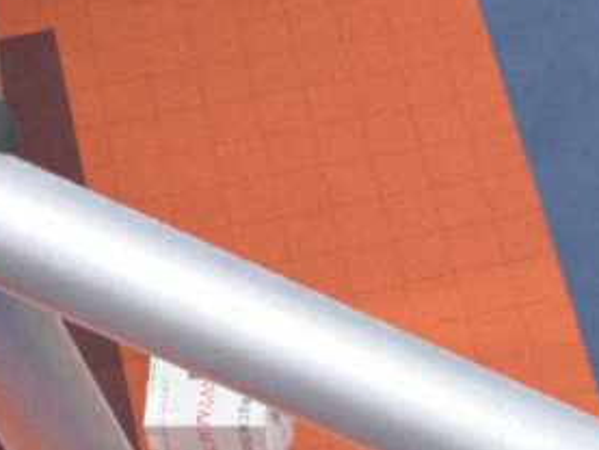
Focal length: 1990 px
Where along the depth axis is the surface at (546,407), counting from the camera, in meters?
0.673 metres
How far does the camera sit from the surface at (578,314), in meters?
2.062 metres
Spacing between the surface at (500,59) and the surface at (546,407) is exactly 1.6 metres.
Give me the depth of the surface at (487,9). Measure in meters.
2.285 metres
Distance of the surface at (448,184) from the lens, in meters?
1.285 metres
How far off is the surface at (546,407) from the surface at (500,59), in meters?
1.6 metres
